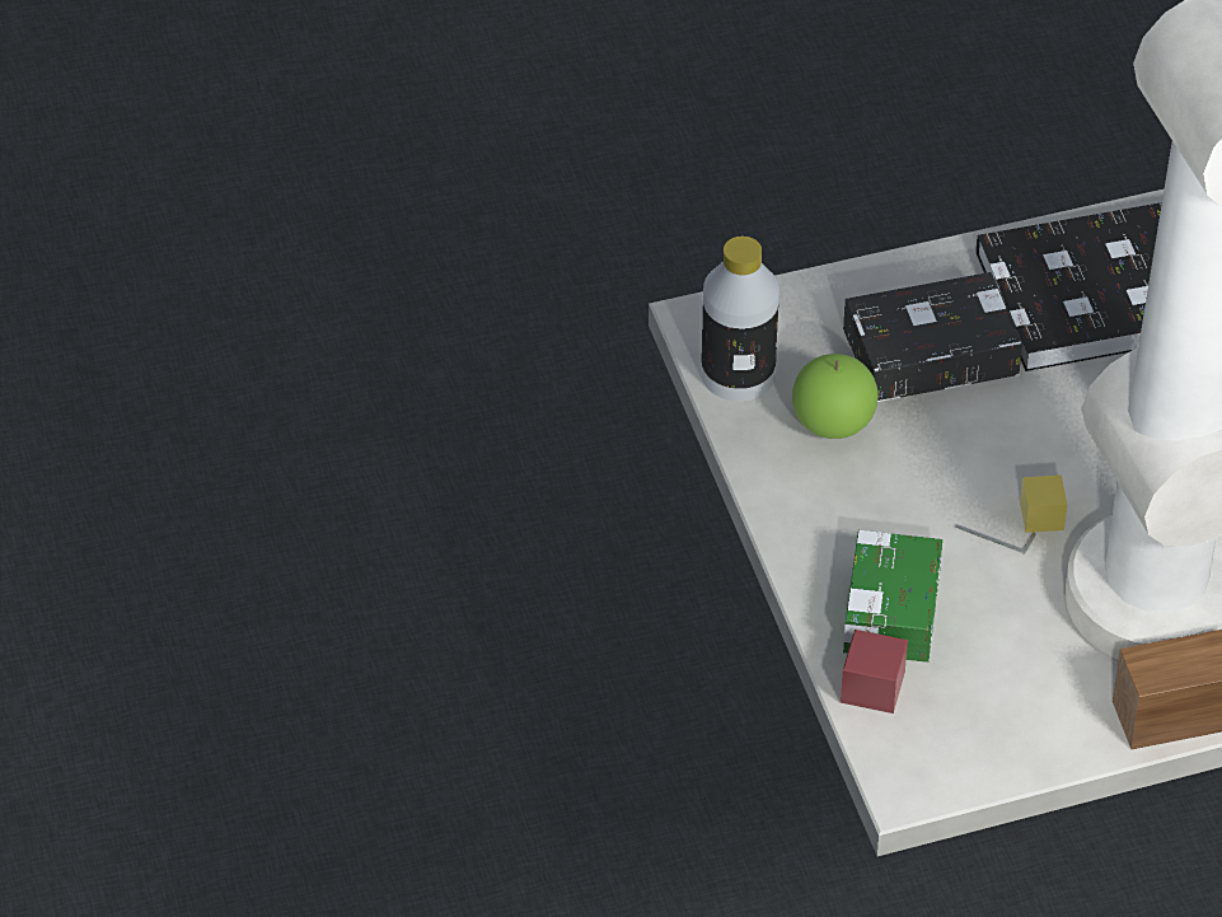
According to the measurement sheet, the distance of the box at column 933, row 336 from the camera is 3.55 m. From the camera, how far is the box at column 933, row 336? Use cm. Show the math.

Distance = 355.0 cm (from the question)
Answer: 355.0 cm
